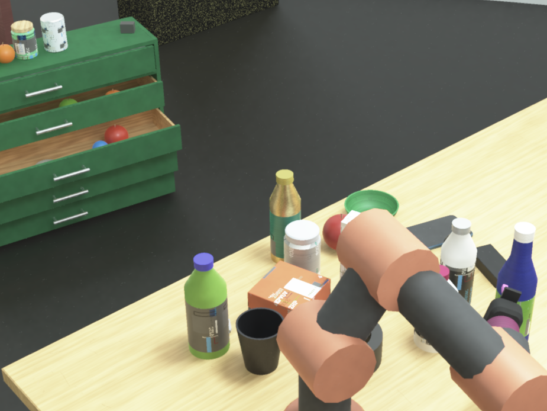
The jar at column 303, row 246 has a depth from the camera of 1.74 metres.
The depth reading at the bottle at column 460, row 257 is 1.66 metres.
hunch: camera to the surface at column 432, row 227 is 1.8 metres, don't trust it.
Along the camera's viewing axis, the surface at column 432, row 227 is 1.92 metres out.
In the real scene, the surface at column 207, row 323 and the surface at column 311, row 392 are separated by 0.26 metres, point to point.
